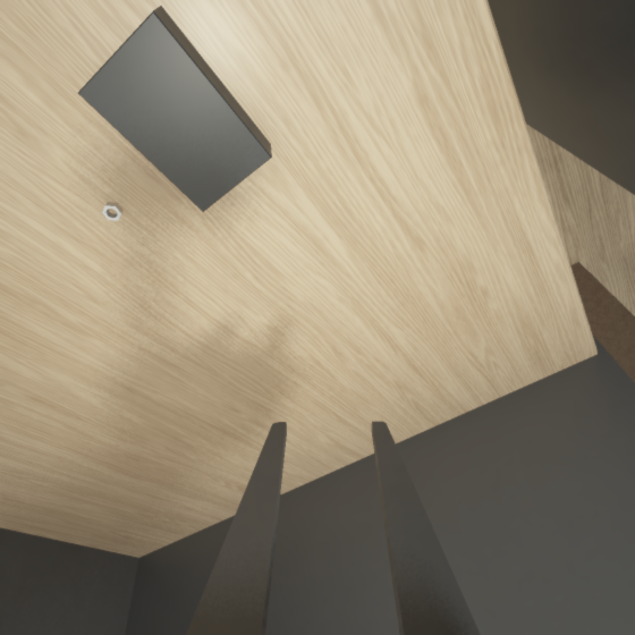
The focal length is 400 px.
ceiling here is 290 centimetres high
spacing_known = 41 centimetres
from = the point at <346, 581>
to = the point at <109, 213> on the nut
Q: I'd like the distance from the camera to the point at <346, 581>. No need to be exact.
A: 42 centimetres
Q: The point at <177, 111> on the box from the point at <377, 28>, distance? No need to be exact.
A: 10 centimetres
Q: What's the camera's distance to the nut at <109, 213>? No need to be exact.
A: 24 centimetres
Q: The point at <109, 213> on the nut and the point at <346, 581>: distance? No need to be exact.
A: 41 centimetres
